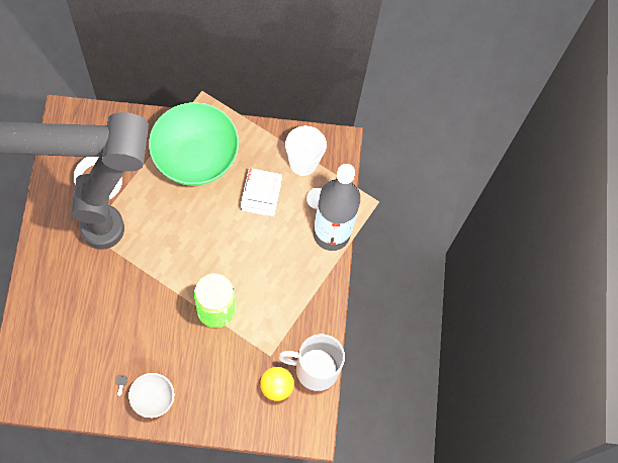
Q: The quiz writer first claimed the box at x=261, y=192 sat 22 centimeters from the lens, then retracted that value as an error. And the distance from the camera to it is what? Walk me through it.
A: Actual span ≈ 6.7 cm
Edges: (245, 188), (277, 195)
Apparent span = √((277 - 245)² + (195 - 188)²) = 33 px
Focal length ≈ 970 px
Distance = focal length × actual span / apparent span = 970 × 6.7 / 33 = 196.9 cm
